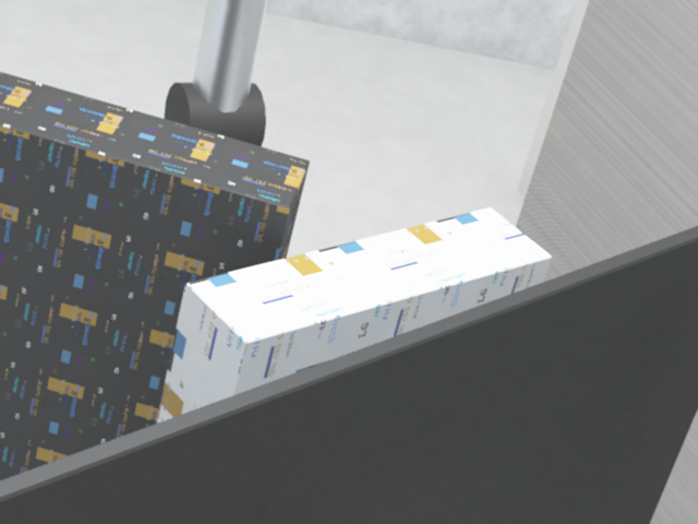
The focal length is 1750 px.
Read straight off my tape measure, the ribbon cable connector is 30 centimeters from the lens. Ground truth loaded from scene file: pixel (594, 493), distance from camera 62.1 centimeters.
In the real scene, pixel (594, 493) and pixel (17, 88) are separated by 27.9 centimeters, point to point.
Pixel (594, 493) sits 62.1 centimeters from the camera.
